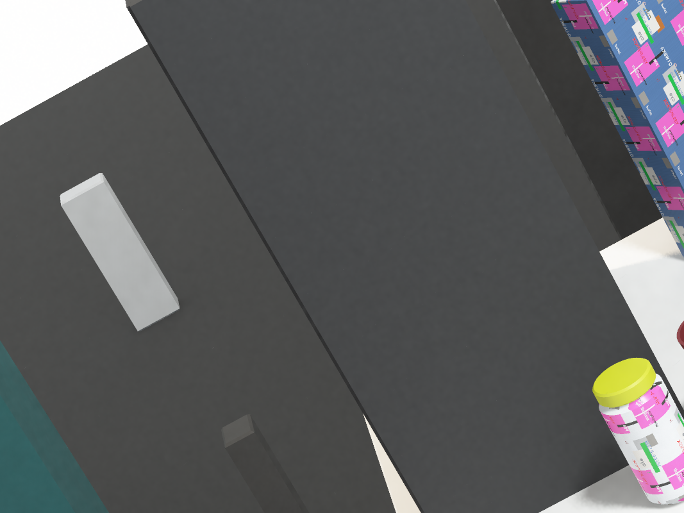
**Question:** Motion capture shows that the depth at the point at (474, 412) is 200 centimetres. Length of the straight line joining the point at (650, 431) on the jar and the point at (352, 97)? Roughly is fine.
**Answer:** About 30 centimetres.

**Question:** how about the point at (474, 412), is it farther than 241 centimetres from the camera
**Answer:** No.

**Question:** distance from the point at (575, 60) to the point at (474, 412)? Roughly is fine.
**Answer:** About 131 centimetres.

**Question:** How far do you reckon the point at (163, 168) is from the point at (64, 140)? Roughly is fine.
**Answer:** About 45 centimetres.

